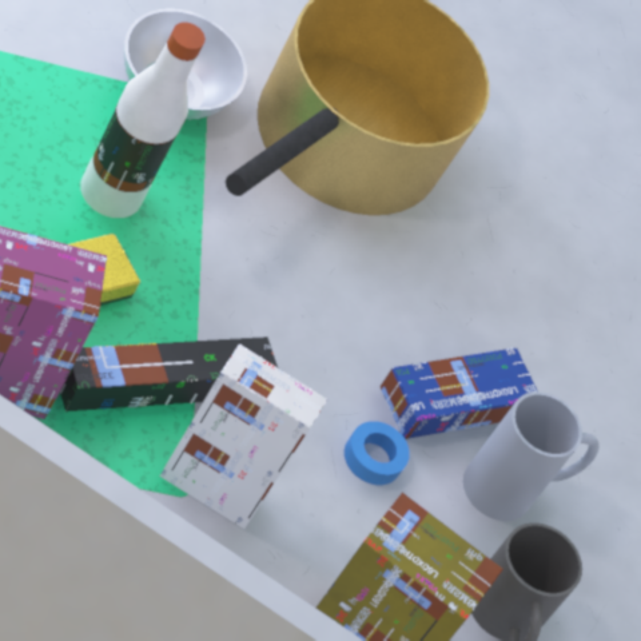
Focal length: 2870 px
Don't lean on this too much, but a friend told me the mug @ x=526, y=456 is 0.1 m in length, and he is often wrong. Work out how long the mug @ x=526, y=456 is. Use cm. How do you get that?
Depth ≈ 259.3 cm
Endpoints: (470, 500), (574, 414)
Apparent span = √((574 - 470)² + (500 - 414)²) = 135 px
True span = depth · apparent span / focal length = 259.3 · 135 / 2870 = 12.2 cm
